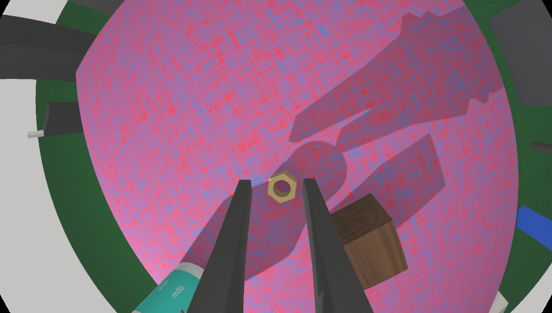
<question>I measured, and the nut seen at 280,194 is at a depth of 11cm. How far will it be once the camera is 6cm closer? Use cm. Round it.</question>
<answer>5</answer>
